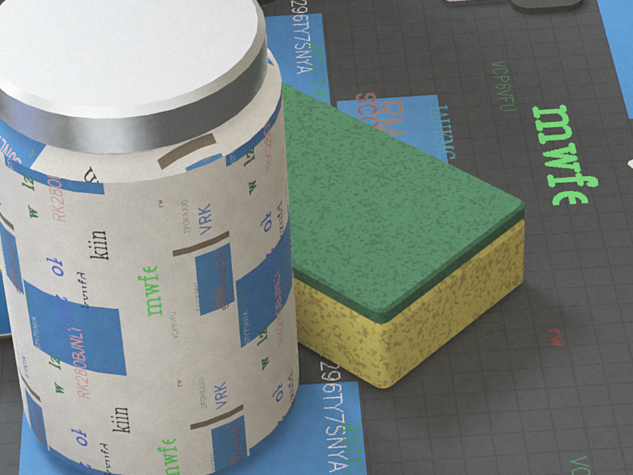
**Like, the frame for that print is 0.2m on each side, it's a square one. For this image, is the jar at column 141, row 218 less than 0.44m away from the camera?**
no

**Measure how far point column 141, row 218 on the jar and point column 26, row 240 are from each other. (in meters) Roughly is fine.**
0.04m

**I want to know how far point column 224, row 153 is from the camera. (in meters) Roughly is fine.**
0.6m

